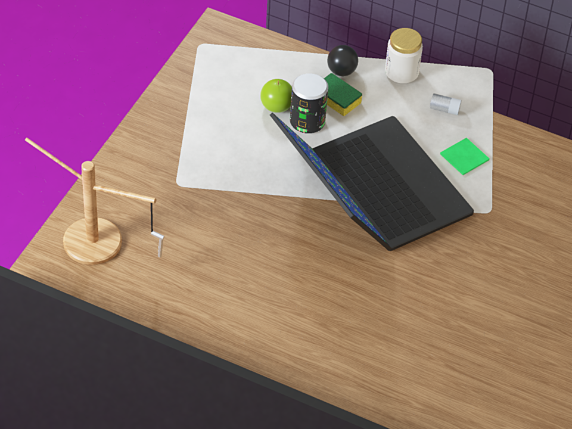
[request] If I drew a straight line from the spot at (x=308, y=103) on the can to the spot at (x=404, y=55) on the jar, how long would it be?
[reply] 0.26 m
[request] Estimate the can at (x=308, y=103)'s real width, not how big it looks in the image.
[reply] 0.07 m
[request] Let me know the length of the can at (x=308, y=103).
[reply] 0.13 m
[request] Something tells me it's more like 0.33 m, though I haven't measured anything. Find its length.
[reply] 0.13 m
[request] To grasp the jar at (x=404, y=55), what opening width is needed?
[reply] 0.07 m
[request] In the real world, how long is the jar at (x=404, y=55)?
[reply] 0.12 m
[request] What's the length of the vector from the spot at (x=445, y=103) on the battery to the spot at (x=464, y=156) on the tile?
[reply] 0.13 m
